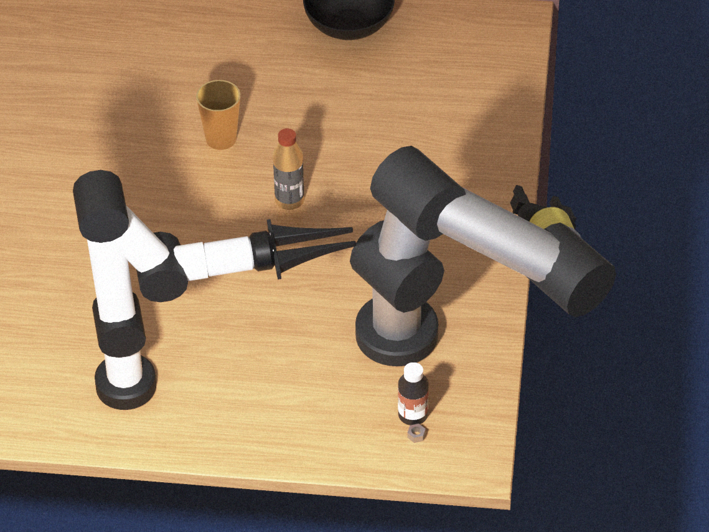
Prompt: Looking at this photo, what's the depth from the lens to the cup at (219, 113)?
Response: 4.73m

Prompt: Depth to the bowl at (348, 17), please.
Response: 5.03m

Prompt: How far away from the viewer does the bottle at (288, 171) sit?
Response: 4.65m

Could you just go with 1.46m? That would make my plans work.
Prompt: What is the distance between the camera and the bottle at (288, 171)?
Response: 4.65m

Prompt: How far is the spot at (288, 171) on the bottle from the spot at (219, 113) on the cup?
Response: 0.18m

